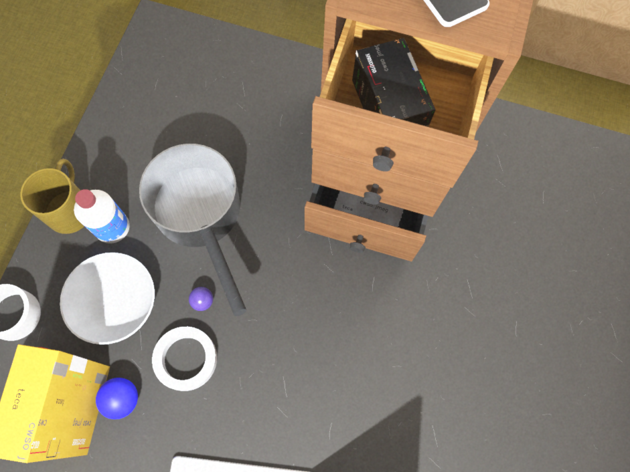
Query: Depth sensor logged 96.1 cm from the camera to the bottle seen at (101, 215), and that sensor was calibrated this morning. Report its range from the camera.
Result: 96.1 cm
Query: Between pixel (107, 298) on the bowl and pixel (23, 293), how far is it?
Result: ~13.3 cm
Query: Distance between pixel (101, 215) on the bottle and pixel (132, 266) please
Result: ~10.9 cm
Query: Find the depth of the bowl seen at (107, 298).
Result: ~102.4 cm
